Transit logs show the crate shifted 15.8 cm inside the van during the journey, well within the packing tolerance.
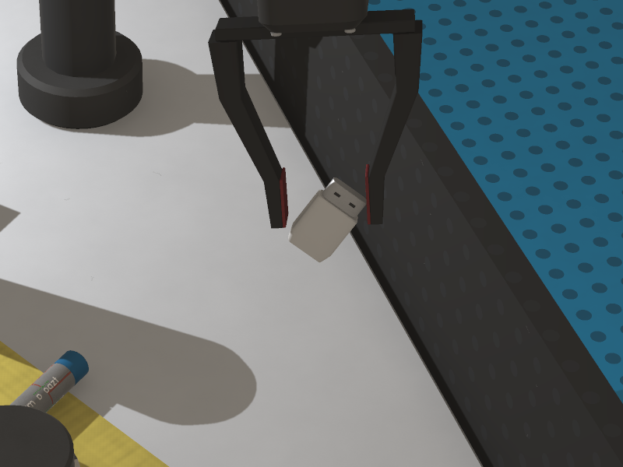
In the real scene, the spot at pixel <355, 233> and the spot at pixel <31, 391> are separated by 28.3 cm, point to point.
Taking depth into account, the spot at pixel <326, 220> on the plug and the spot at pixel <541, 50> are 208.1 cm apart.
